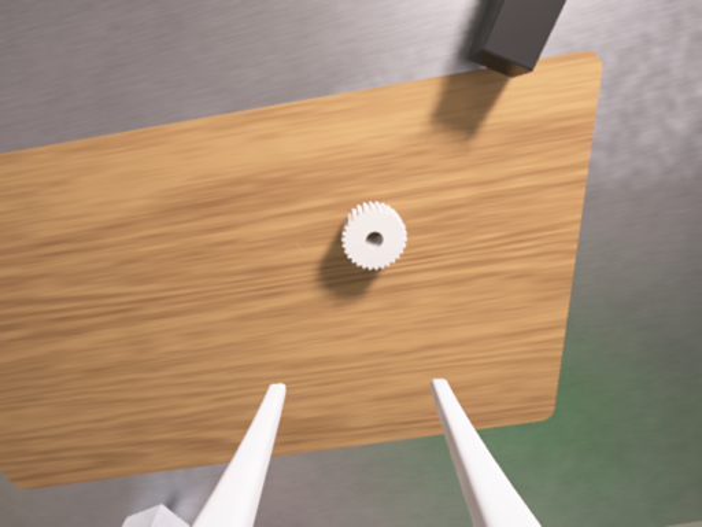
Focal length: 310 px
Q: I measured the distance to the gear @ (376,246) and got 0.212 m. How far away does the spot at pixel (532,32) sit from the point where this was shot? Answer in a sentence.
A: The z-distance from the camera to the spot at pixel (532,32) is 0.16 m.
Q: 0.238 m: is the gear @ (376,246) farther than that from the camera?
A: Nope
